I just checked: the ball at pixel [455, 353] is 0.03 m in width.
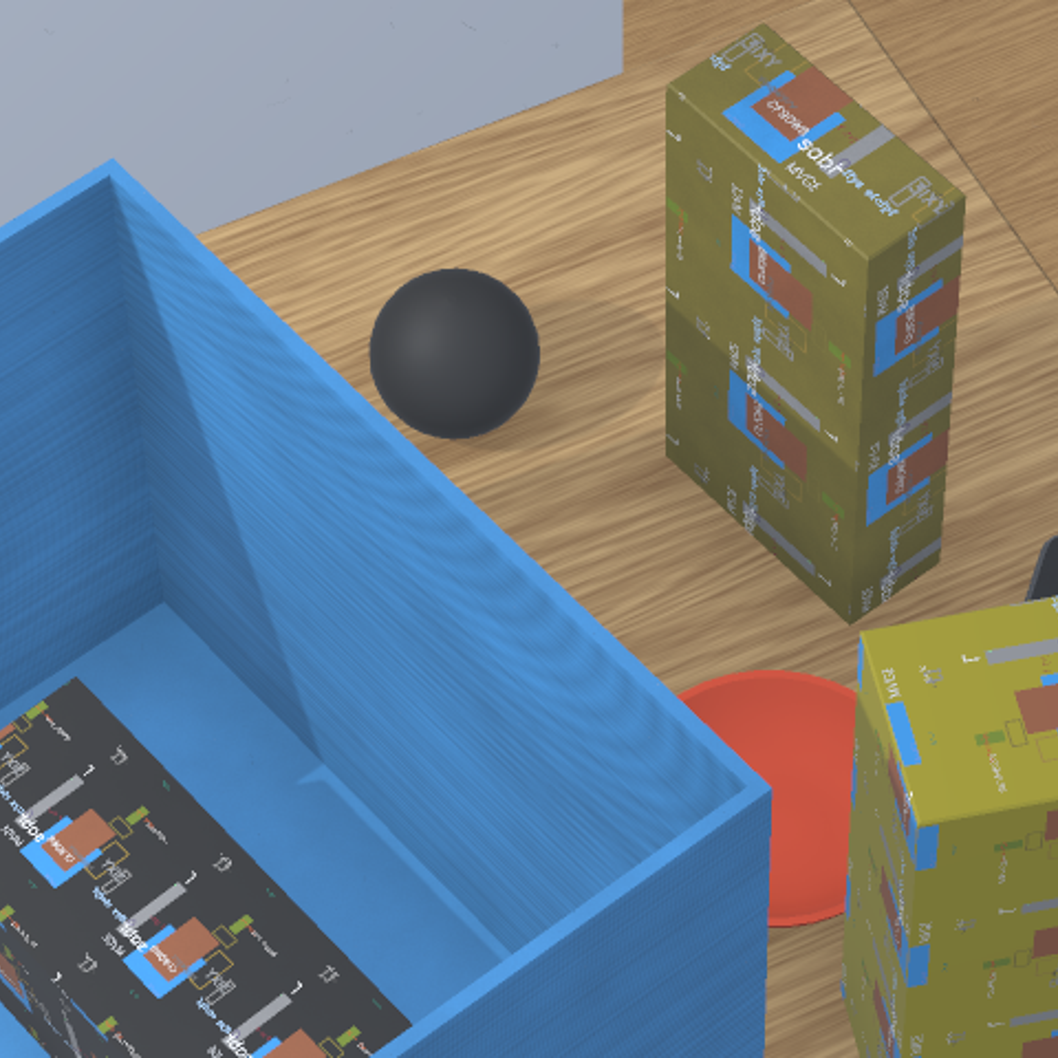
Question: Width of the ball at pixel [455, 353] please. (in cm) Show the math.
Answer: Actual size ≈ 3.0 cm (your figure)
Answer: 3.0 cm
